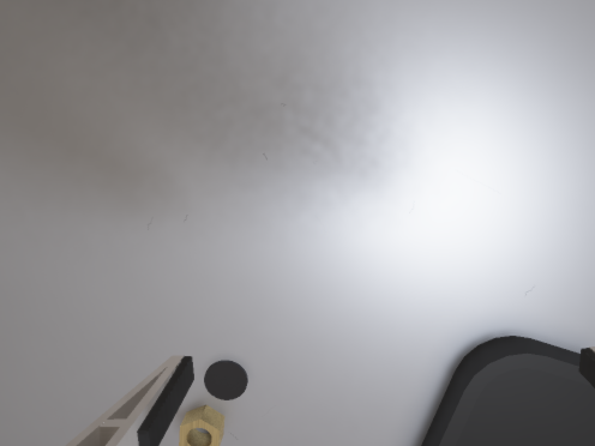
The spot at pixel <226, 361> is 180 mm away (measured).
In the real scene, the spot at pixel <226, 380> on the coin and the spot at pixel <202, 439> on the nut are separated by 29 mm, point to point.
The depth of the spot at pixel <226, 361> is 180 mm.
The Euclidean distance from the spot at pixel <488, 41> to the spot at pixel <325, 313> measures 118 mm.
